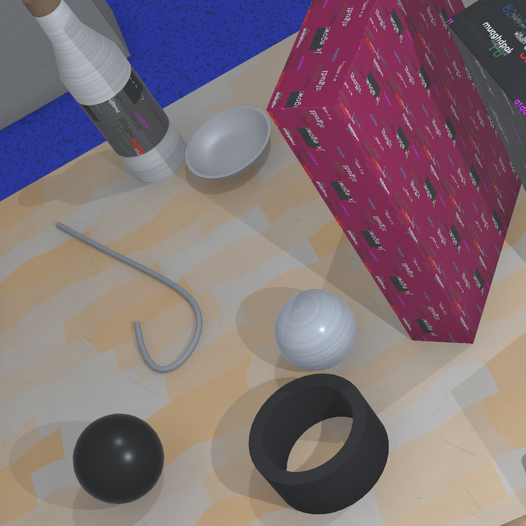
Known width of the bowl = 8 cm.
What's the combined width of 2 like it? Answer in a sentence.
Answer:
Going by the figure you gave, it's 16 cm.
